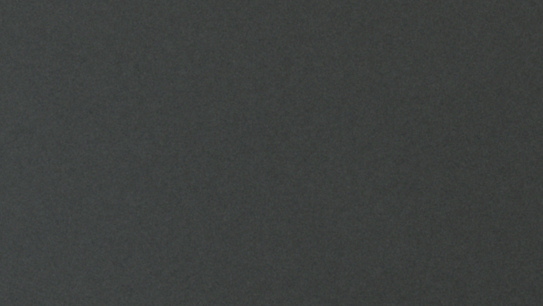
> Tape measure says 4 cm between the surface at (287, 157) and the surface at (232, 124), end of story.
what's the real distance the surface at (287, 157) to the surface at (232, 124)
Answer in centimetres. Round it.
4 cm
